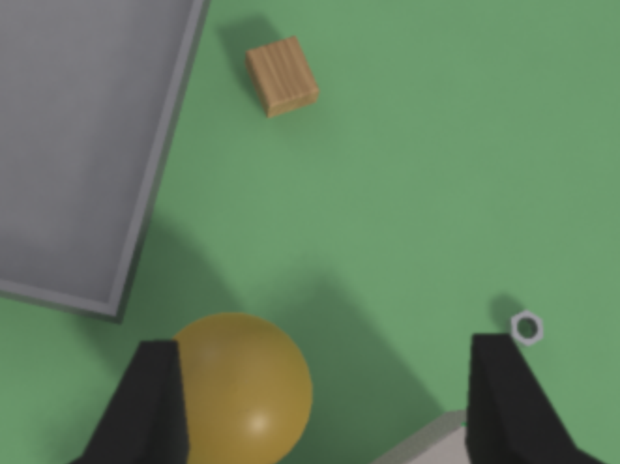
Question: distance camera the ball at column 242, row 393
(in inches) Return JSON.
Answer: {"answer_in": 10.2}

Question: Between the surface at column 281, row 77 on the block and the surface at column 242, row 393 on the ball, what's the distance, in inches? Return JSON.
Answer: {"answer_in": 5.5}

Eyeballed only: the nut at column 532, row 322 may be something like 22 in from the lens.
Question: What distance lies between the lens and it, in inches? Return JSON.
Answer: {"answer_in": 13}

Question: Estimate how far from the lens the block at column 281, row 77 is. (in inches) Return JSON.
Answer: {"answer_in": 13.2}

